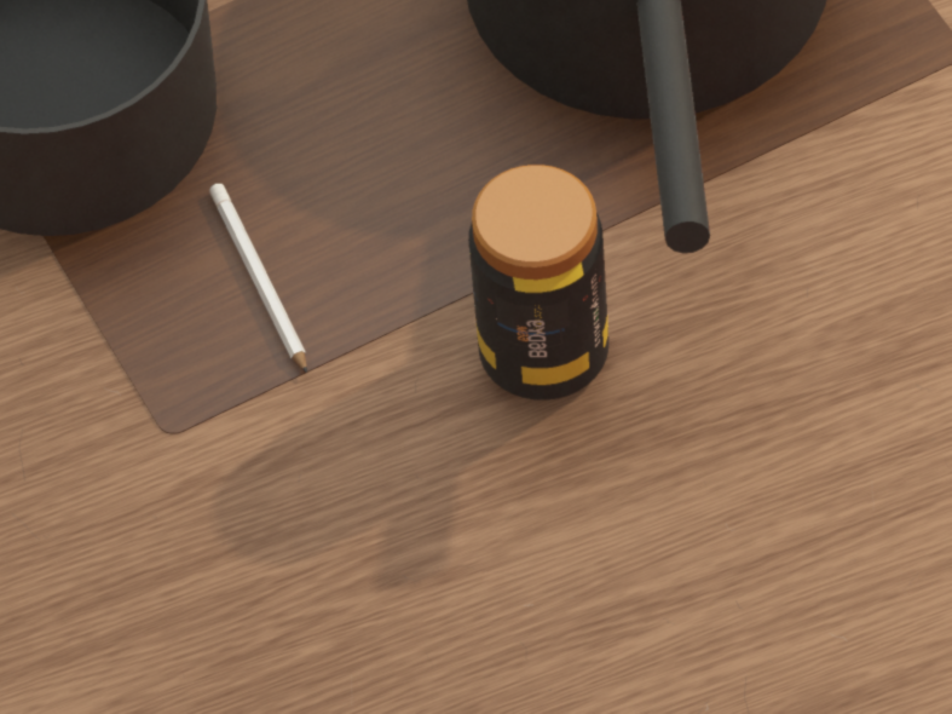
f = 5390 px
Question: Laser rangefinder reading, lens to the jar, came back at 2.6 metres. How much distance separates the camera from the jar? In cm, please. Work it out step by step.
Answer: Distance from the camera = 260.0 cm (as stated)
No estimate is needed, so the answer is 260.0 cm.
